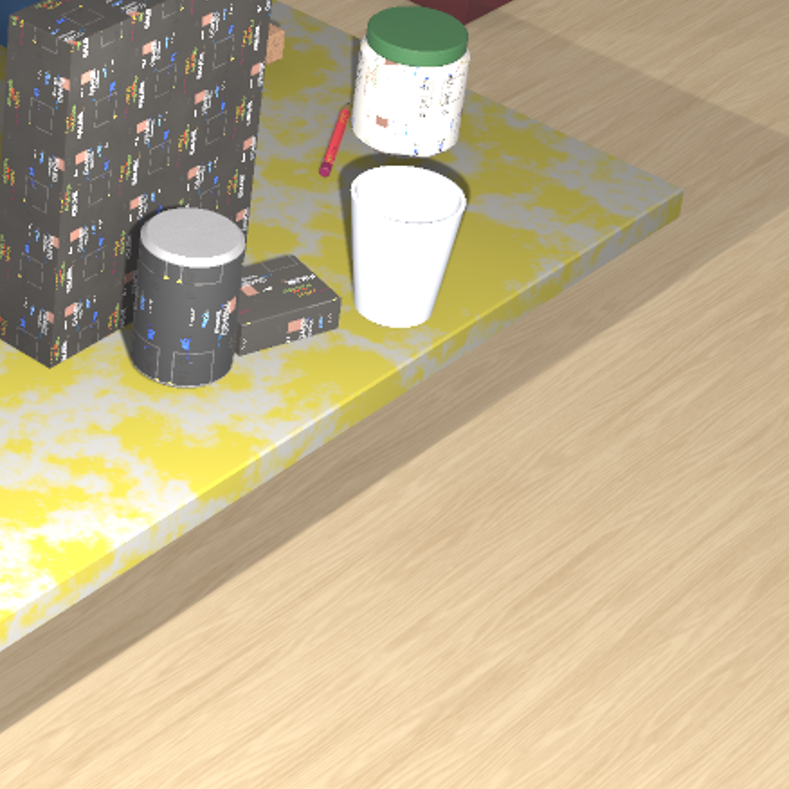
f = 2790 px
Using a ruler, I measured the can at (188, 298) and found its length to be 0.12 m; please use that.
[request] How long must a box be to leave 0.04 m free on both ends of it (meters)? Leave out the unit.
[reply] 0.2
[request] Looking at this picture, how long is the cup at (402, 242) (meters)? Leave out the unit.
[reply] 0.11
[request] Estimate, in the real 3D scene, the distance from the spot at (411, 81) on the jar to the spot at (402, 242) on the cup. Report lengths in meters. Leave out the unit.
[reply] 0.24
